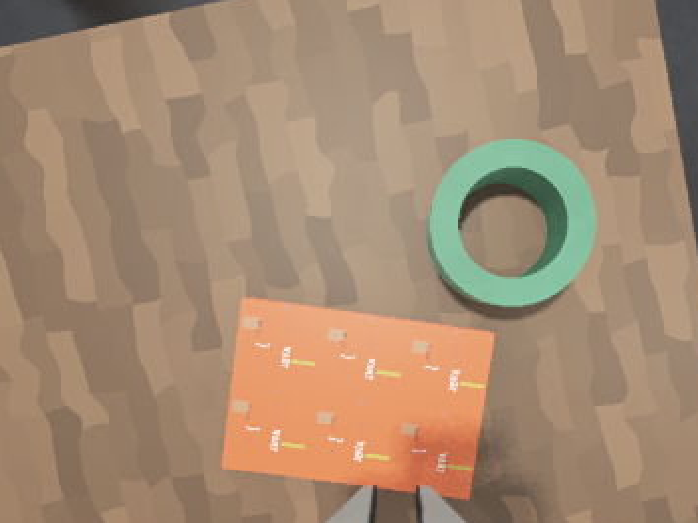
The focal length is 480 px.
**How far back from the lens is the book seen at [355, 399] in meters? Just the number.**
0.358

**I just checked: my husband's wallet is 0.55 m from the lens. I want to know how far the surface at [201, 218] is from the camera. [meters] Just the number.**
0.403

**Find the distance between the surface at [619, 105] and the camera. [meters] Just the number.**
0.371

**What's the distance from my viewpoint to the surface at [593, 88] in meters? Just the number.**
0.375

